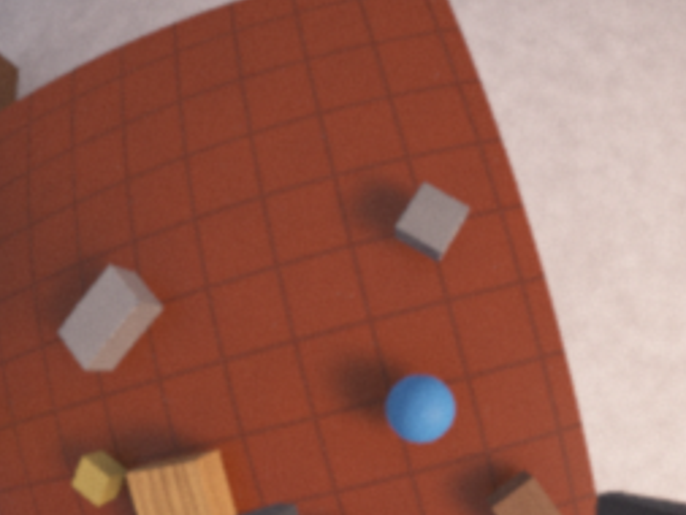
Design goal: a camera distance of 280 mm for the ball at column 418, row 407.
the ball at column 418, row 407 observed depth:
273 mm
